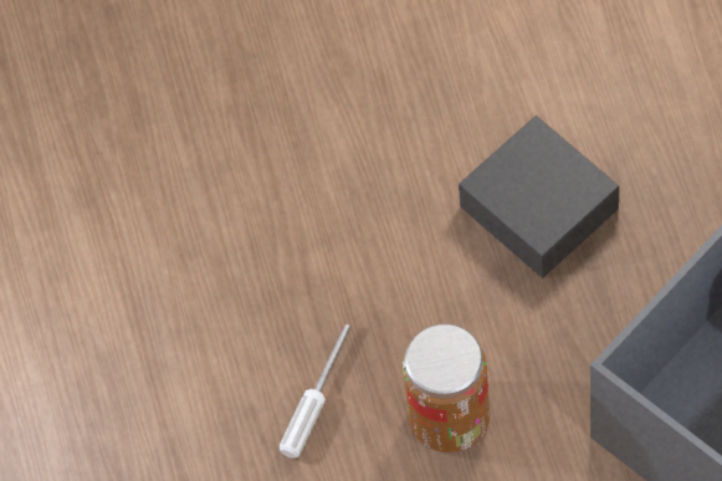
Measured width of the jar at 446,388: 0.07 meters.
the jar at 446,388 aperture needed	0.07 meters
